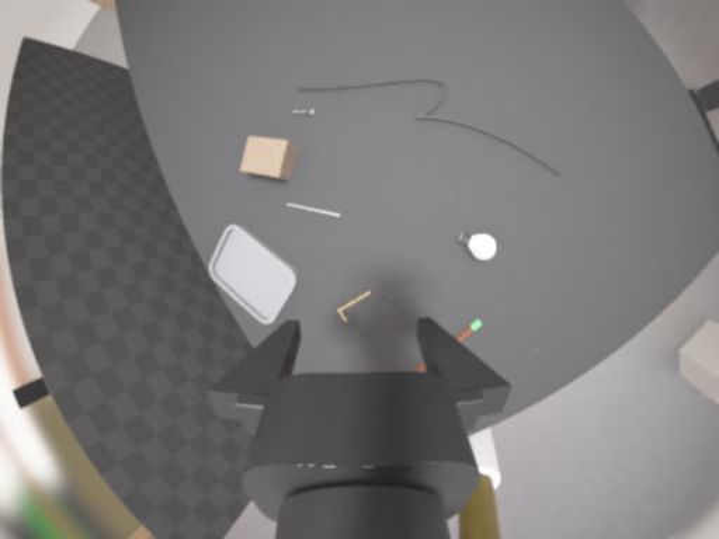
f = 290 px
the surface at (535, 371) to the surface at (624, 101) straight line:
0.44 m.
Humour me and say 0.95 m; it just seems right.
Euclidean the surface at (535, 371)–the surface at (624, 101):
0.44 m.
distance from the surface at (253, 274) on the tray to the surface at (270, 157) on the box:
0.18 m.
